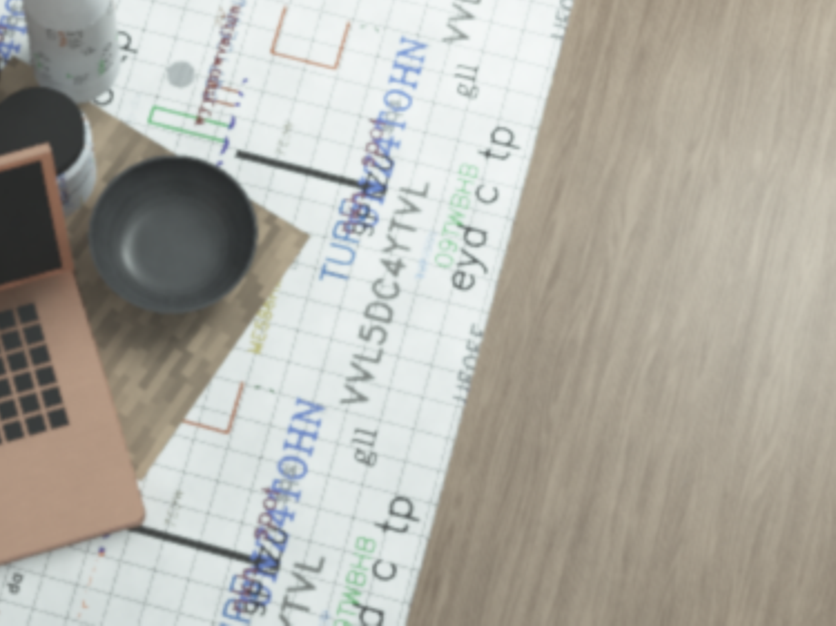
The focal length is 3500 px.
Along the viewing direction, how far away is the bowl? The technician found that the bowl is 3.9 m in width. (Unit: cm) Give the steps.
3.9 m can't be right, so I'll go by the picture.
Actual span ≈ 13.9 cm
Edge pixels: (90, 233), (257, 233)
Apparent span = 257 - 90 = 167 px
Depth = focal length × actual span / apparent span = 3500 × 13.9 / 167 = 291.3 cm
